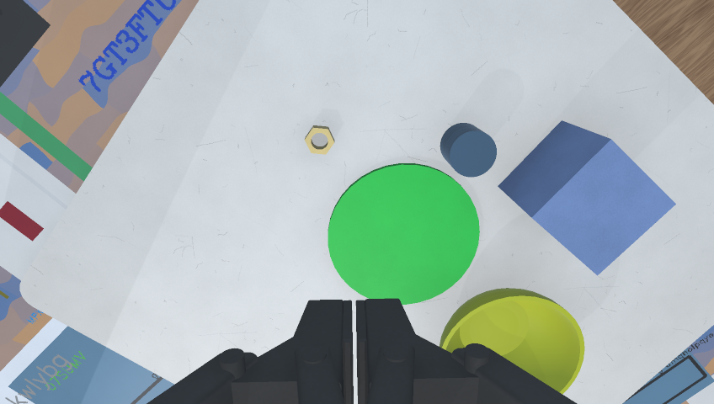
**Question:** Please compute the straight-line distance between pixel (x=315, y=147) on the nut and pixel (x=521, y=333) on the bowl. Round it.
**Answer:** 21 centimeters

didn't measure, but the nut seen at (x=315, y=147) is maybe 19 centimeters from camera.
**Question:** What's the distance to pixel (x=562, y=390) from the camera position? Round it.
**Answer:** 32 centimeters

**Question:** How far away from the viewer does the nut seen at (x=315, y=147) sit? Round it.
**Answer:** 29 centimeters

